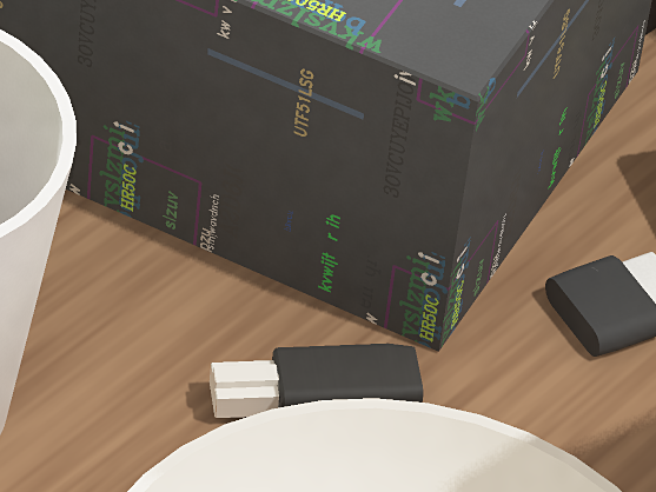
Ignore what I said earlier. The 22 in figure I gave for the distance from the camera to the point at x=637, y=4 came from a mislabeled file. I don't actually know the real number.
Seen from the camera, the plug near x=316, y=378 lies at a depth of 37.8 in.
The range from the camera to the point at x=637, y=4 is 40.6 in.
